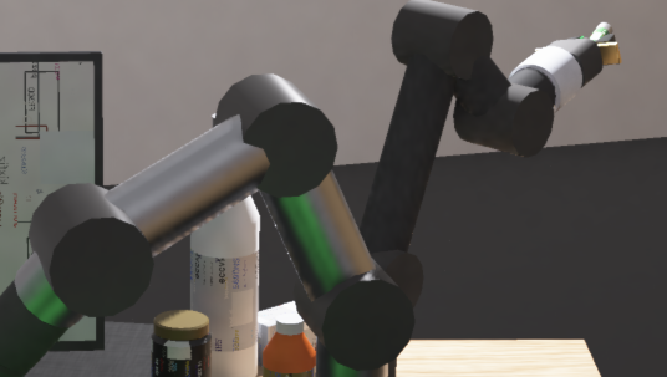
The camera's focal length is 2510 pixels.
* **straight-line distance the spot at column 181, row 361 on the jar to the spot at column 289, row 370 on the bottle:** 12 centimeters.
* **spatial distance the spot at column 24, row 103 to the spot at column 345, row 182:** 323 centimeters.
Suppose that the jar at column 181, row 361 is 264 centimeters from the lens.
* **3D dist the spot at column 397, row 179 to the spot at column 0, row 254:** 42 centimeters.
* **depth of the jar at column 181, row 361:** 264 centimeters.
